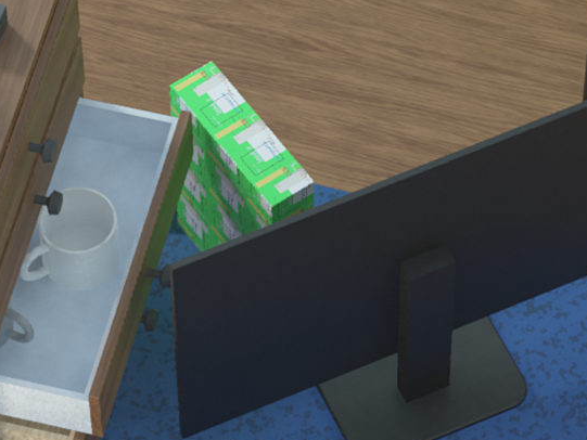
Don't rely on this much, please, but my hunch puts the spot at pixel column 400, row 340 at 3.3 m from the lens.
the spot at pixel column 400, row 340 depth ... 4.42 m.
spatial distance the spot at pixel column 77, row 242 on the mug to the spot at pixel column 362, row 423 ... 0.4 m.
